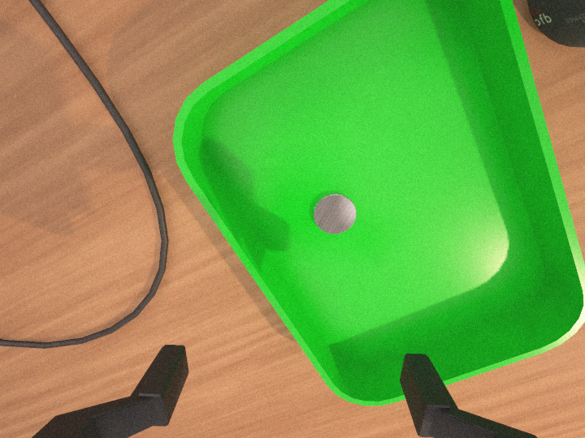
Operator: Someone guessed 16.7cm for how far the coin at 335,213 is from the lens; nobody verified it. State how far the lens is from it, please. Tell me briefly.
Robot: 15.5cm from the camera.
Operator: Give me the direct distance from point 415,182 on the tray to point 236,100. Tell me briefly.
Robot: About 9cm apart.
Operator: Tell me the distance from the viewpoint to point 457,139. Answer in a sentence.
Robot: The camera is 14.1cm from point 457,139.
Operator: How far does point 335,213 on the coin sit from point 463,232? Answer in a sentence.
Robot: That's roughly 6.4cm.
